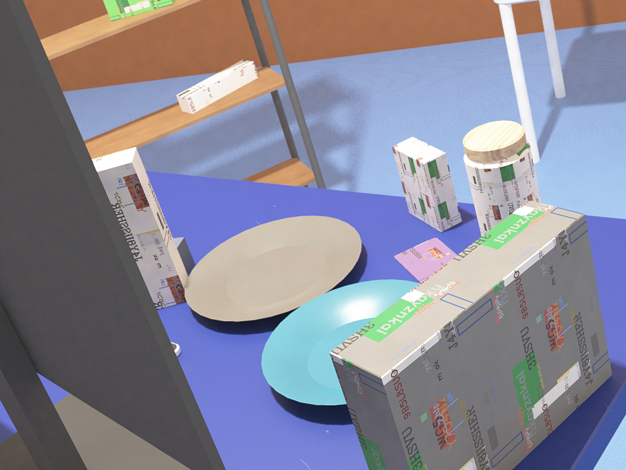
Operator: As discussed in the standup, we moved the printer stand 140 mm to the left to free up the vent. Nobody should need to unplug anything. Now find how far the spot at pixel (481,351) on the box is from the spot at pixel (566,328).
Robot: 99 mm
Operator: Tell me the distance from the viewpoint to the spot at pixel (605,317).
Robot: 909 mm
